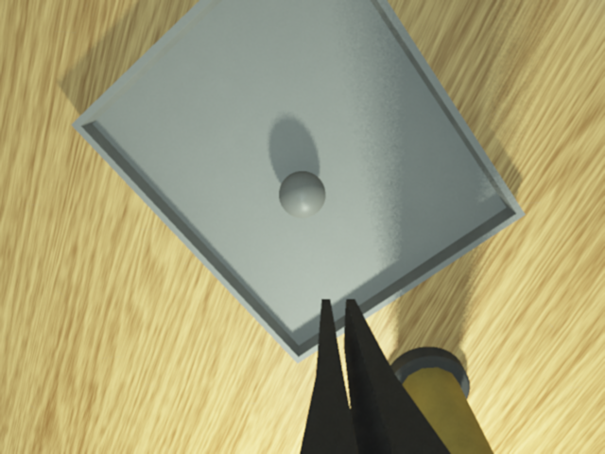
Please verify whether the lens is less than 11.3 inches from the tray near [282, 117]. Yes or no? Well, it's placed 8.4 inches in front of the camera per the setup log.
yes
